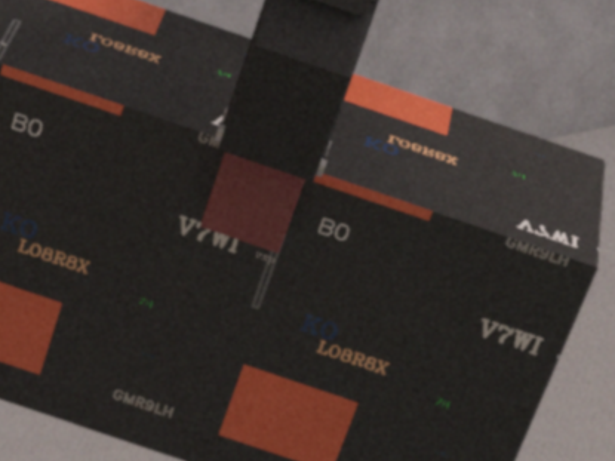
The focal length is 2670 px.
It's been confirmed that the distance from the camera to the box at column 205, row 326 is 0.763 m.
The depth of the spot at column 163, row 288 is 0.759 m.
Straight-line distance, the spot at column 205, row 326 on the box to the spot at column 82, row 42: 0.088 m.
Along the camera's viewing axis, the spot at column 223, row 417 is 0.777 m out.
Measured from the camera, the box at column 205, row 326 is 0.763 m away.
